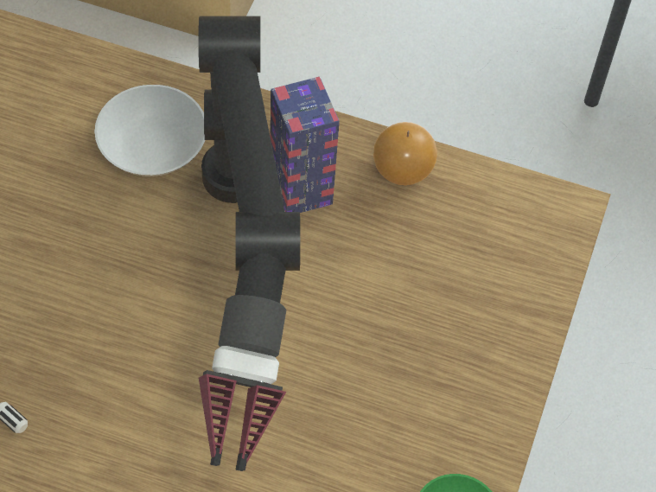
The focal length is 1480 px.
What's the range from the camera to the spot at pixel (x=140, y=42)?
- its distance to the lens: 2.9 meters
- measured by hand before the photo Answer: 2.9 meters
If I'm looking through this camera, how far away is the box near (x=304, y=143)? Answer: approximately 1.83 meters
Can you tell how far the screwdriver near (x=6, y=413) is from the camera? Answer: approximately 1.76 meters
